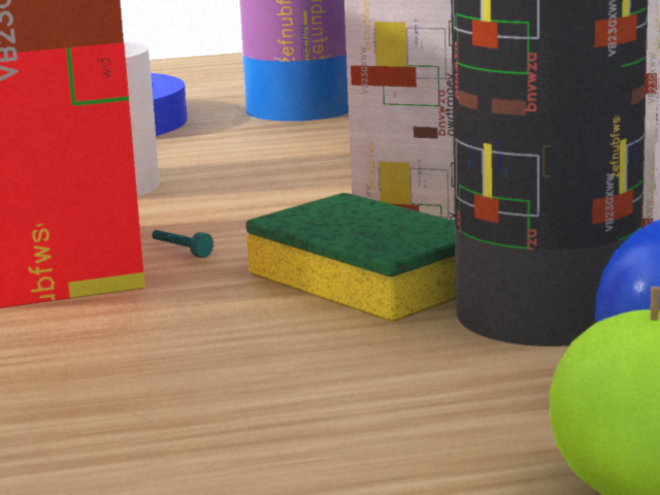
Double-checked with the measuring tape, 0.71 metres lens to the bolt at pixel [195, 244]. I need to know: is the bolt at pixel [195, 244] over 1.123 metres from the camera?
No

